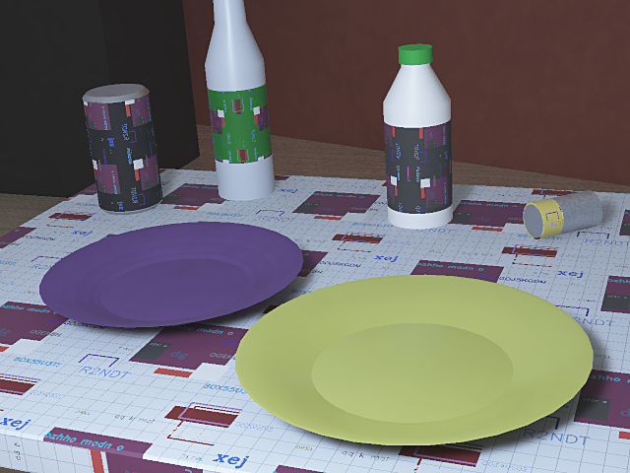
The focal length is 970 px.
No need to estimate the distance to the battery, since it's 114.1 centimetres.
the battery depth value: 114.1 centimetres
